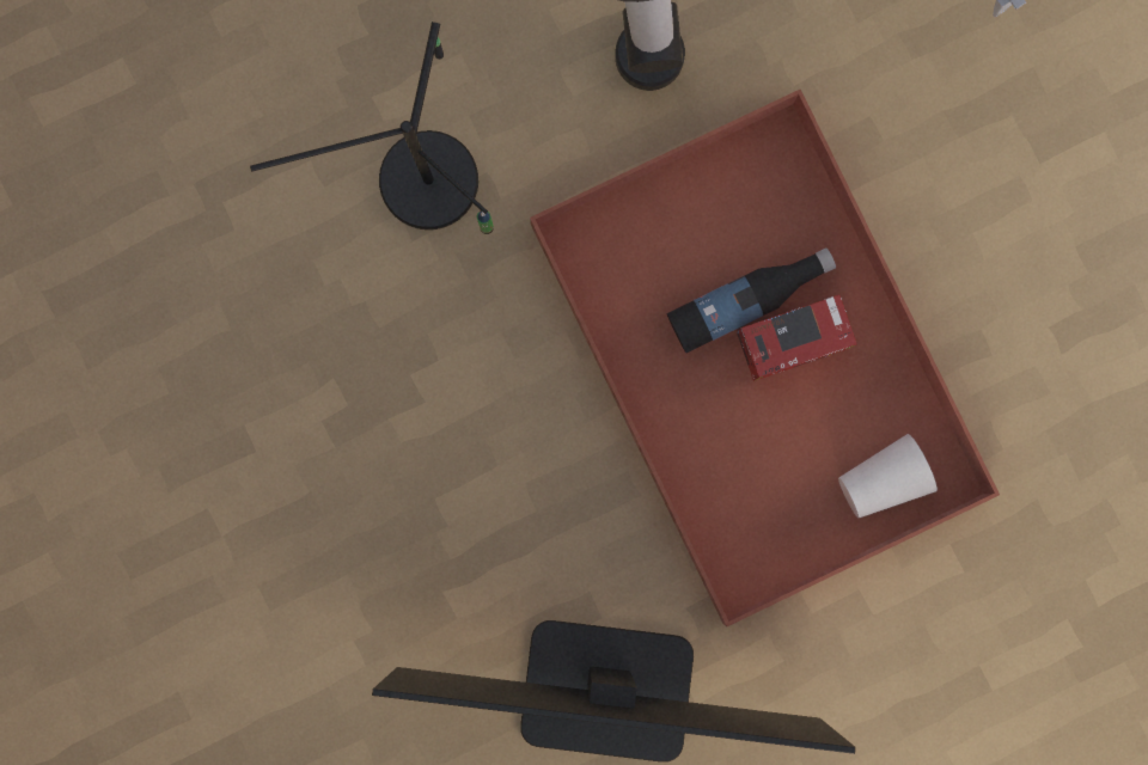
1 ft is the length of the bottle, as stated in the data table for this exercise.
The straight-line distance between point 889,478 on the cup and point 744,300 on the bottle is 1.3 ft.
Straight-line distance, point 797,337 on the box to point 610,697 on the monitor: 2.4 ft.
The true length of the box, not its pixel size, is 0.6 ft.
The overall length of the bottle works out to 1 ft.
